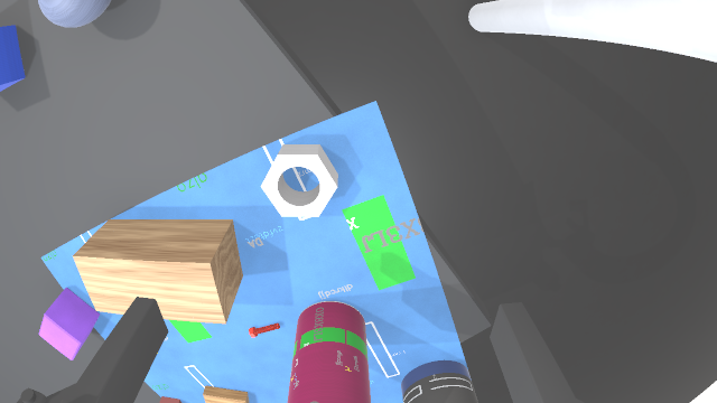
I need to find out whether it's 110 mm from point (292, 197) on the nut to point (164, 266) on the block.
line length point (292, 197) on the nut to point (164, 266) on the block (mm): 89
